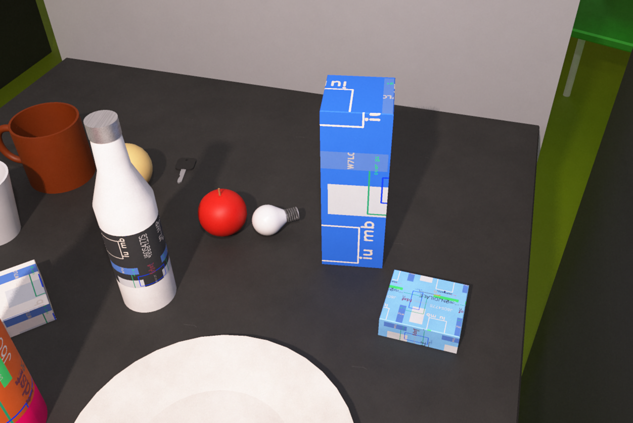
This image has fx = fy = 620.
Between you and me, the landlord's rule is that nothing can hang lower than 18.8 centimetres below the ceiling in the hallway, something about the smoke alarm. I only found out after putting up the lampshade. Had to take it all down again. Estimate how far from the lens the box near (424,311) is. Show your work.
Actual size: about 8.2 cm
Endpoints: (384, 302), (462, 319)
Size in the image = sqrt((462 - 384)^2 + (319 - 302)^2) = 80 px
Distance = focal length * actual size / size in the image = 620 * 8.2 / 80 = 63.5 cm
